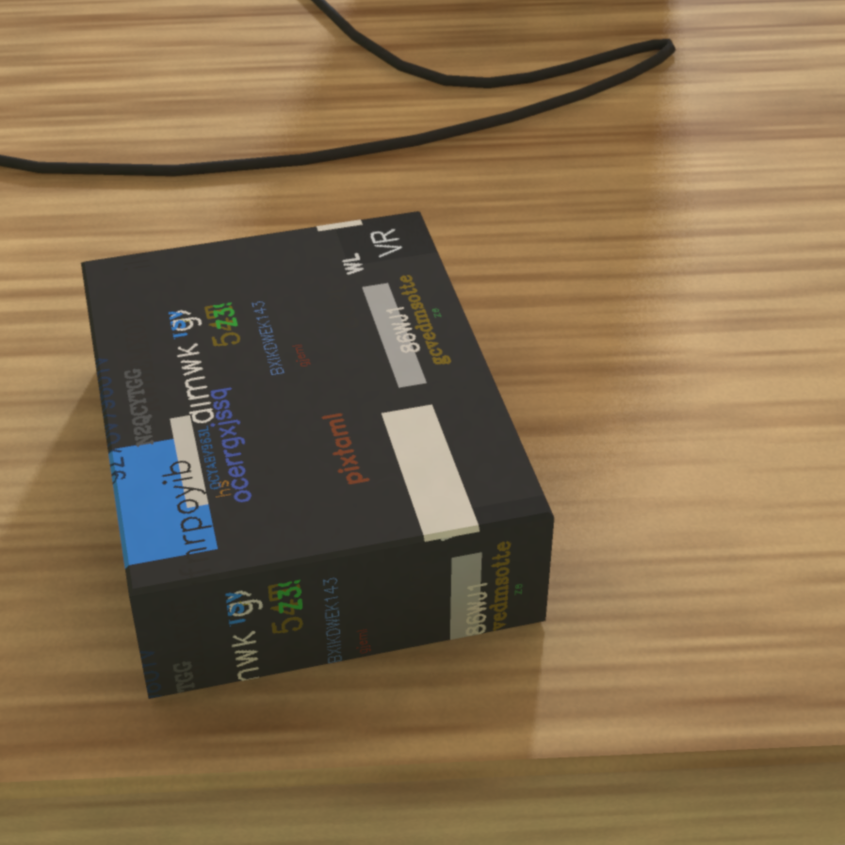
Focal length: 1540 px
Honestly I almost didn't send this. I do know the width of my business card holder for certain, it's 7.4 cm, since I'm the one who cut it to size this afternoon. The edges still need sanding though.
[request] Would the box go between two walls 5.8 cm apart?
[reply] No.
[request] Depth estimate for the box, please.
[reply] The depth is 27.5 cm.
